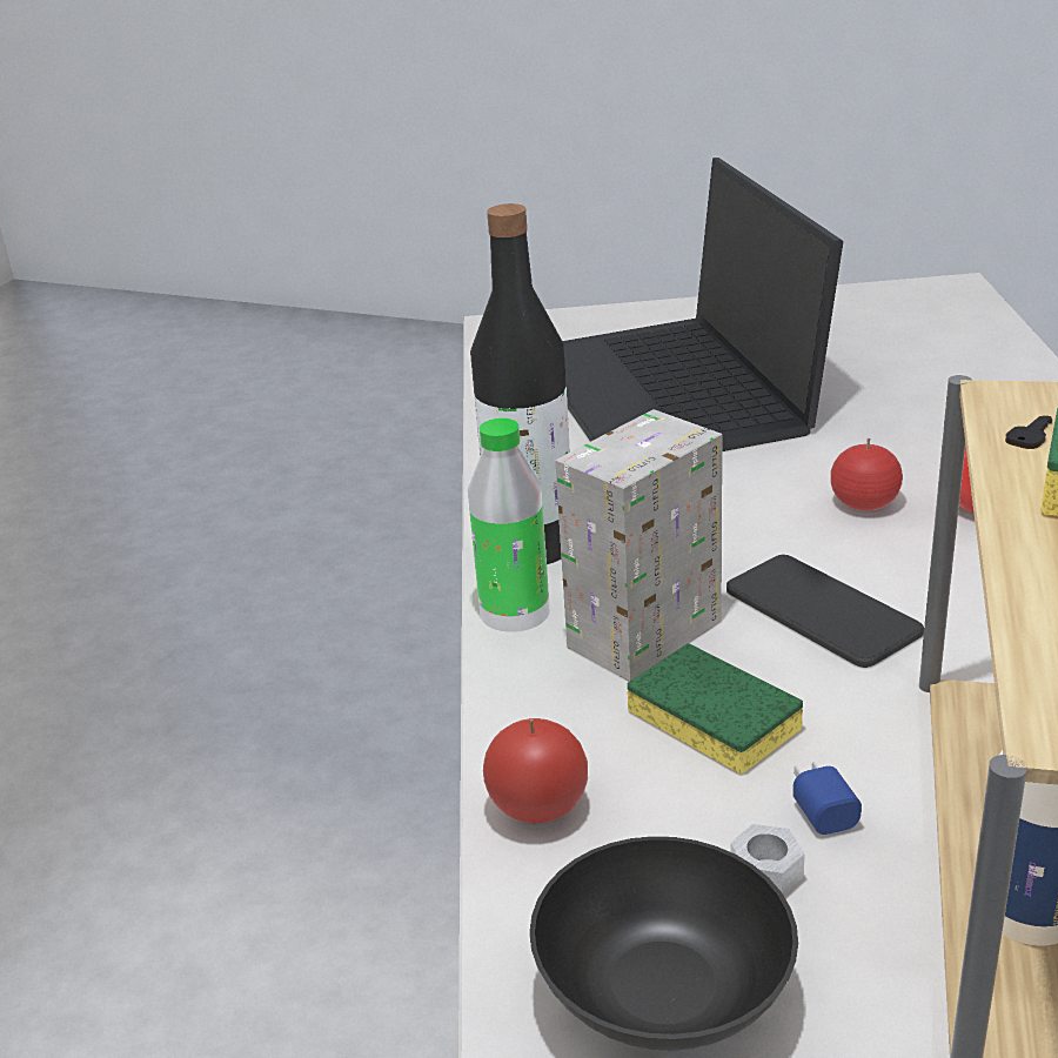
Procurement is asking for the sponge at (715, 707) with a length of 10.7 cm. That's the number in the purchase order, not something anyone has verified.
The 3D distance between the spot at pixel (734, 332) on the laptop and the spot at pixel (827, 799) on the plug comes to 72.9 cm.
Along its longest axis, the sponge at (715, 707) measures 11.1 cm.
